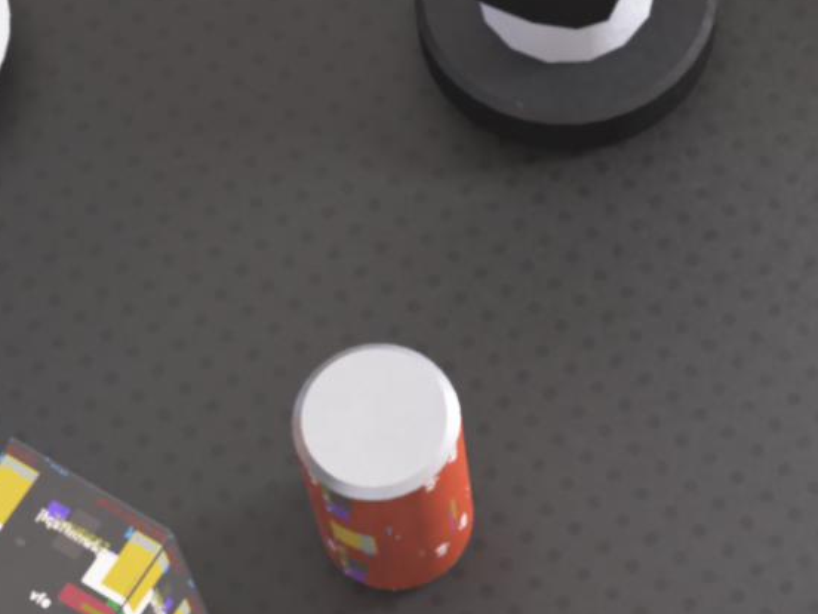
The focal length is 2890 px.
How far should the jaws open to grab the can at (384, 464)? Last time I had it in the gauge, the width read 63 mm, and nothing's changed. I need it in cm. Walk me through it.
Real size: about 6.3 cm (your figure)
Answer: 6.3 cm
